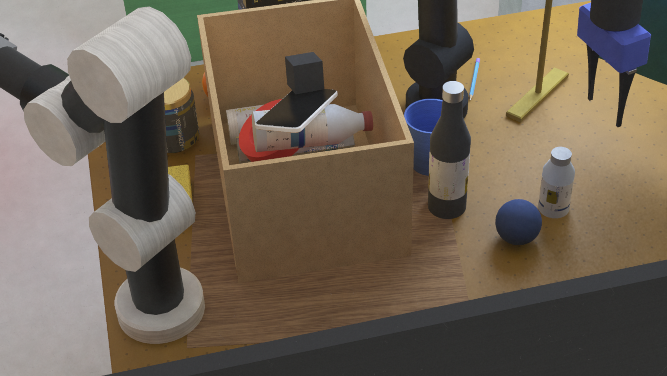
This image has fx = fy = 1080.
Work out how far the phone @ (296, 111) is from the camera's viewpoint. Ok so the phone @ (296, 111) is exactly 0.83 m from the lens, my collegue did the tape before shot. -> 0.83 m.
